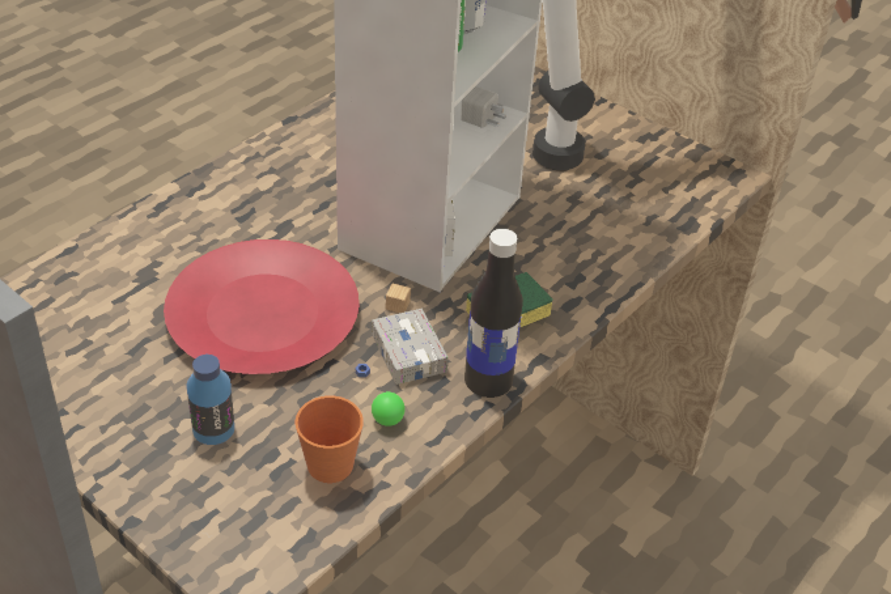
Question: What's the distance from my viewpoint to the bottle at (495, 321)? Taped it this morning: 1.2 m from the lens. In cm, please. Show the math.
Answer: Distance from the camera = 120.0 cm, as given
So the depth is 120.0 cm.
